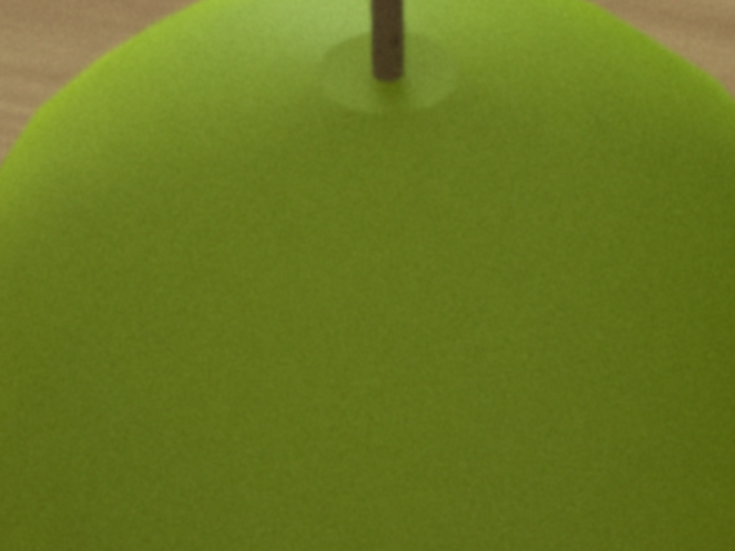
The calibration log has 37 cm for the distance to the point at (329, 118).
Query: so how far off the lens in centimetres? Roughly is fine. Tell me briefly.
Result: That's given as 37 cm.
